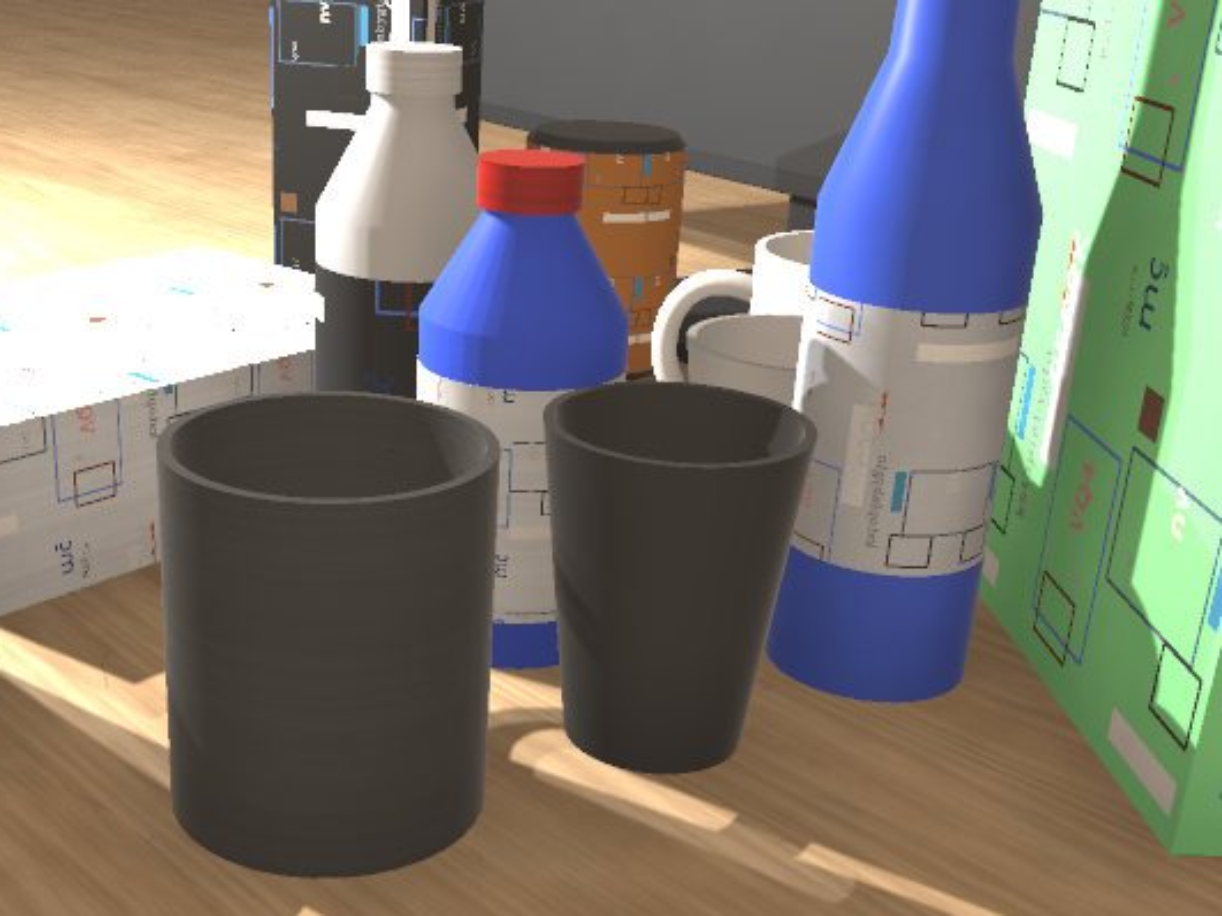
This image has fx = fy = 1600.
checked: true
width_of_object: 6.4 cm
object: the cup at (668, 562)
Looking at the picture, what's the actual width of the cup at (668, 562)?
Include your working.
Actual span = 6.4 cm (from the question)
So the width is 6.4 cm.
